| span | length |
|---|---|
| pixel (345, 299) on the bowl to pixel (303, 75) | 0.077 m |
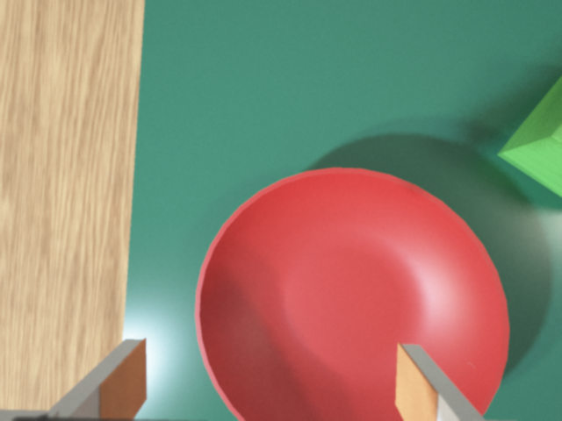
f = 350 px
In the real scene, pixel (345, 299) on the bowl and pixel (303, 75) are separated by 0.077 m, point to point.
